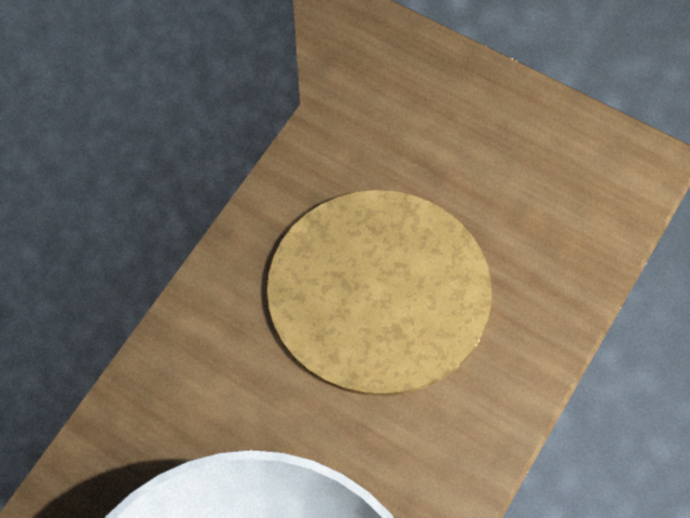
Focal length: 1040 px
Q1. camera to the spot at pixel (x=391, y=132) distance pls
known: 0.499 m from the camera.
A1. 0.499 m, going by the figure you gave.

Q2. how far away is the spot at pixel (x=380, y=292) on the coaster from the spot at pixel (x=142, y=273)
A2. Straight line: 0.102 m.

